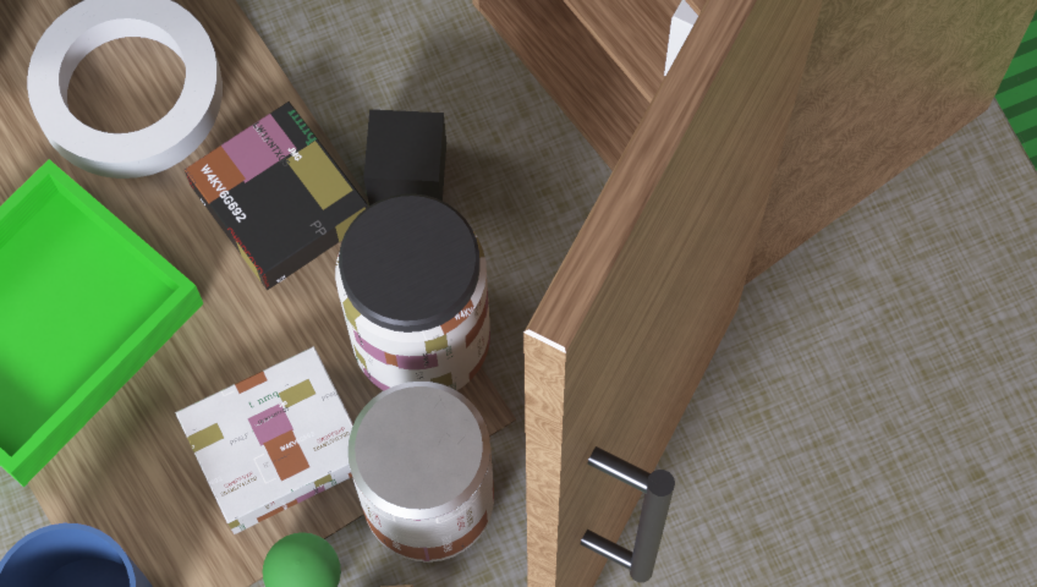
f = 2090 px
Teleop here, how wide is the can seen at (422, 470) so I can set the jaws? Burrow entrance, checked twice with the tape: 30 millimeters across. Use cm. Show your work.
Distance from the camera ≈ 107.5 cm
Opposite edges: (354, 479), (490, 464)
Size in pixels = sqrt((490 - 354)^2 + (479 - 464)^2) = 137 px
Real size = distance from the camera * size in pixels / focal length = 107.5 * 137 / 2090 = 7.0 cm
